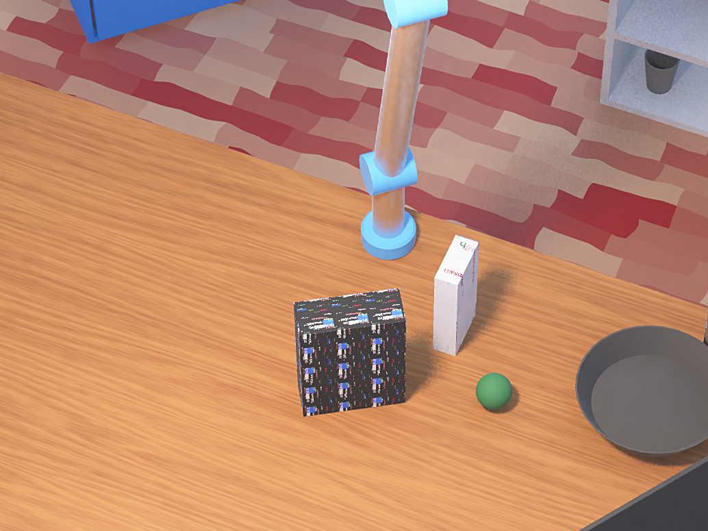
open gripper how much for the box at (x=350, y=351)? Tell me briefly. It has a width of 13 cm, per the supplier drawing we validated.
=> Based on your figure, 13 cm.
